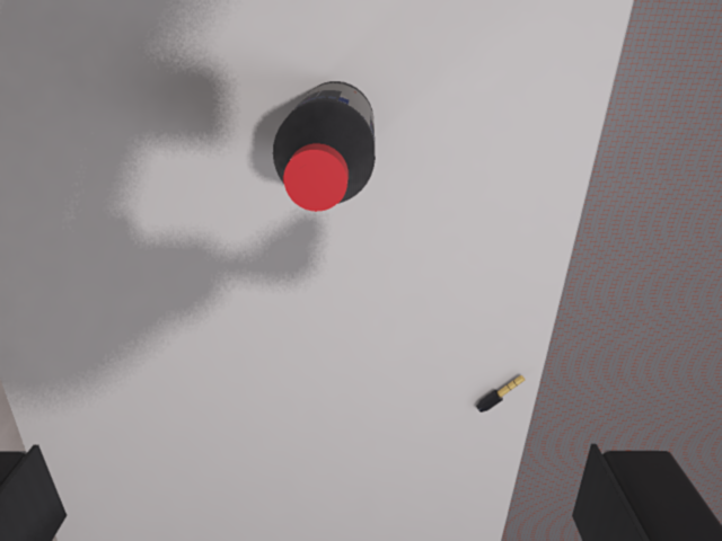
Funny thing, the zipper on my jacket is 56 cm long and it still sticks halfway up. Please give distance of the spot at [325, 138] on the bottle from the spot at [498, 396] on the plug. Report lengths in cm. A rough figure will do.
34 cm
